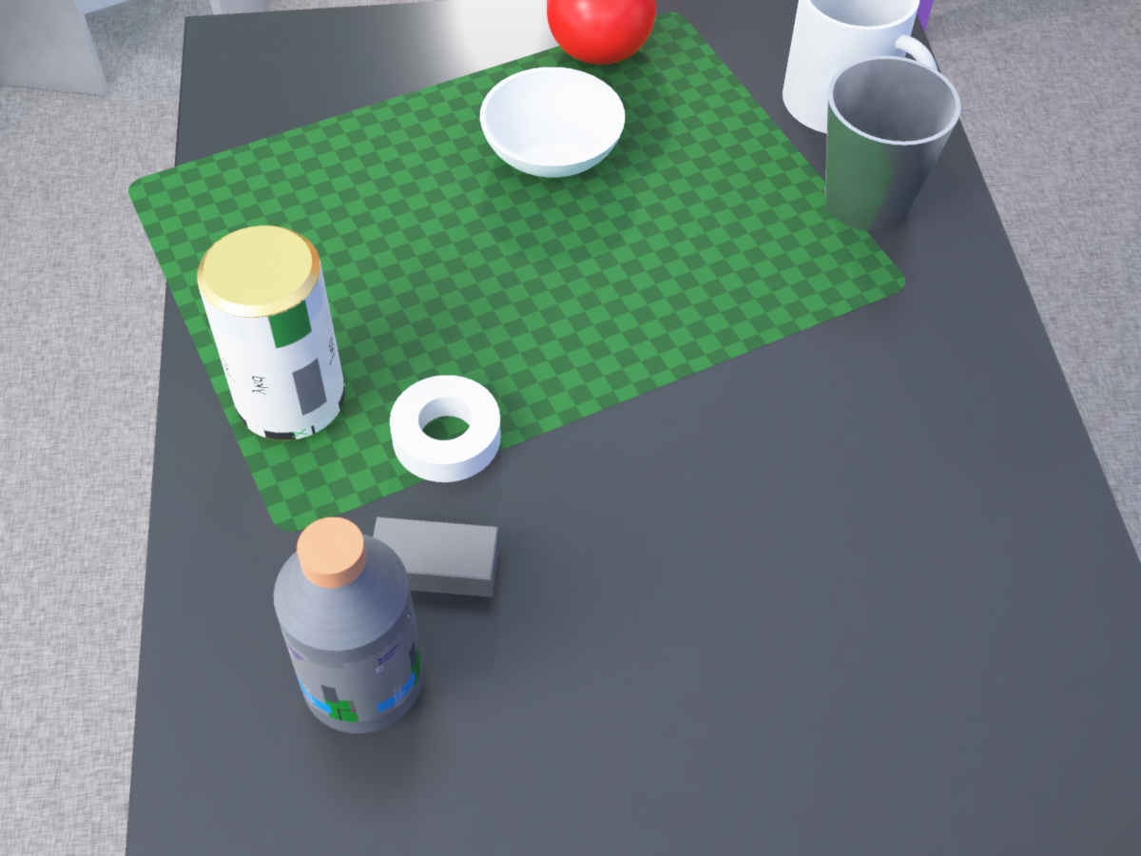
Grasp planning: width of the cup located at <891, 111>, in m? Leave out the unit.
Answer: 0.076
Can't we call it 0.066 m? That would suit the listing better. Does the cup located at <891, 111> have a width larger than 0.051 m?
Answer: yes
